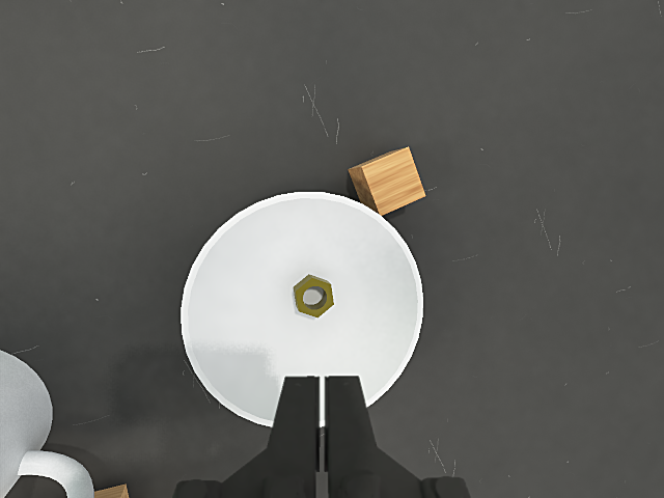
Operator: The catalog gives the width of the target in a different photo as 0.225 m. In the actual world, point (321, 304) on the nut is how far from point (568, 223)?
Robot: Roughly 0.166 m.
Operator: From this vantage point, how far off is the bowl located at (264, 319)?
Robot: 0.225 m.
